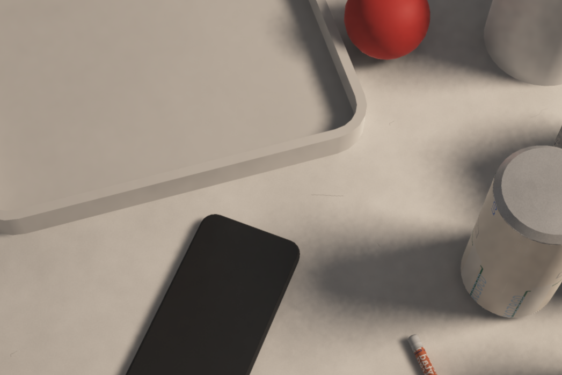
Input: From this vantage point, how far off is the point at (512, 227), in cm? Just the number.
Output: 57
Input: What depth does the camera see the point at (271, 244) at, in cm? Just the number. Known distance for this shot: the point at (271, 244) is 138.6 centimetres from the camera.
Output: 138.6
